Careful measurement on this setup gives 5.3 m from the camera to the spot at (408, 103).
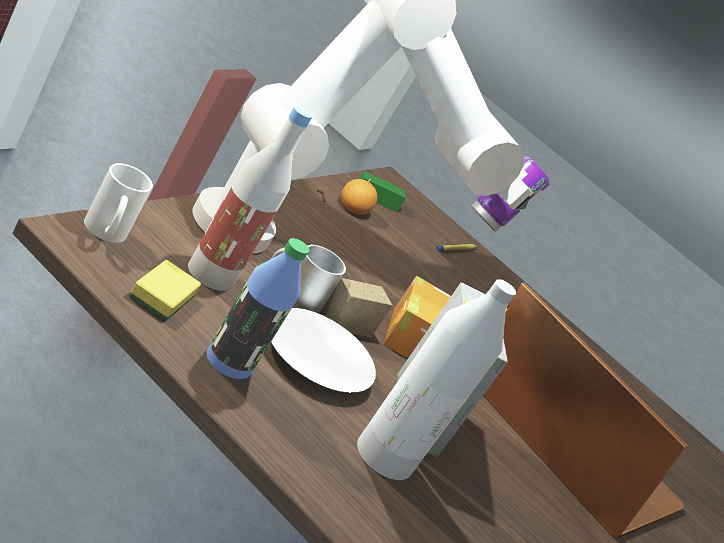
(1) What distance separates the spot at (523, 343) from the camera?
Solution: approx. 1.62 m
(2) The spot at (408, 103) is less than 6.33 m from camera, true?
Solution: yes
